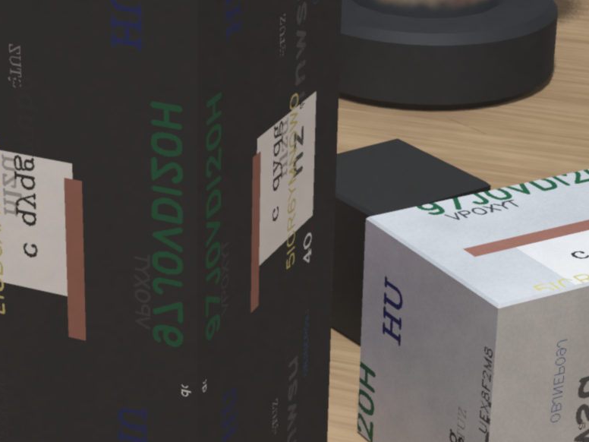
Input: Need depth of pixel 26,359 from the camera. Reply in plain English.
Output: The distance between the lens and pixel 26,359 is 40.2 cm.
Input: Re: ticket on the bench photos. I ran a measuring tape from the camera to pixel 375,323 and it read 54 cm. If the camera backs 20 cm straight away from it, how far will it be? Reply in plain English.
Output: That comes to 74 cm.
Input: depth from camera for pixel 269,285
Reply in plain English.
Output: The depth at pixel 269,285 is 40.3 cm.
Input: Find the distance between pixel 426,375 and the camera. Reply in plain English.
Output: The z-distance from the camera to pixel 426,375 is 52.1 cm.
